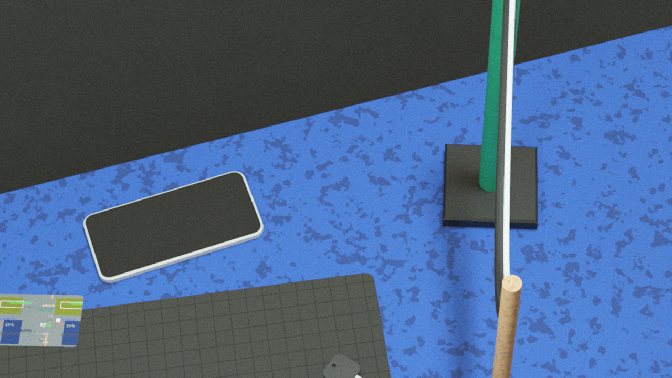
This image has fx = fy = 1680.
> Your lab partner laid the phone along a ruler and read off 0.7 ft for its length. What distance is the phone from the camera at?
~6.9 ft
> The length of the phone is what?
0.7 ft
